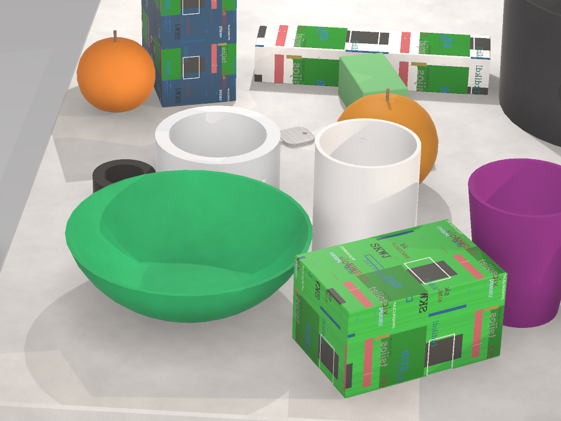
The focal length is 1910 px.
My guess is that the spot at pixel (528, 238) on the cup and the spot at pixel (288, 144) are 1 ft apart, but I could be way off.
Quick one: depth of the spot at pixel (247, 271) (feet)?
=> 4.5
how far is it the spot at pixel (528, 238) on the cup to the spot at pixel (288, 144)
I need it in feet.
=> 1.1
